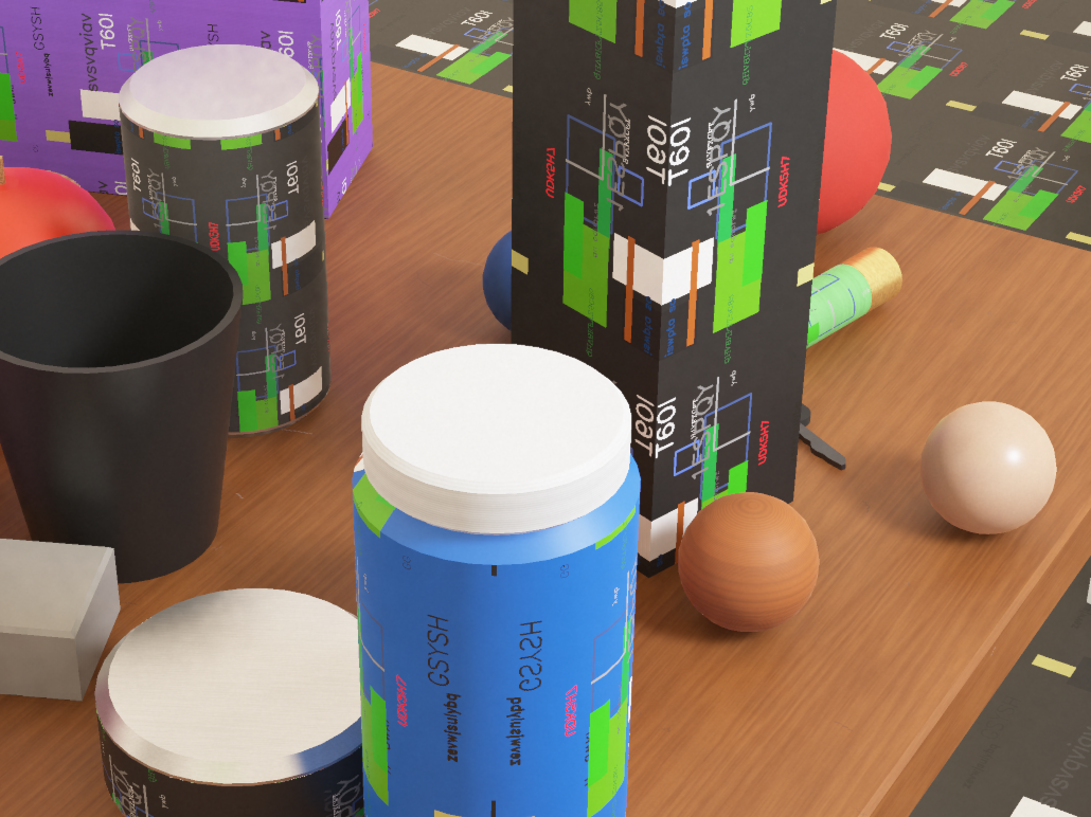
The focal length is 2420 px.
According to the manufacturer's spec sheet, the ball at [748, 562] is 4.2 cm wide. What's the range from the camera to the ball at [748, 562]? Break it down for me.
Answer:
Physical size ≈ 4.2 cm, as given
Endpoints: (678, 561), (819, 561)
Size in pixels = 819 − 678 = 141 px
Depth = focal length × physical size / size in pixels = 2420 × 4.2 / 141 = 72.1 cm
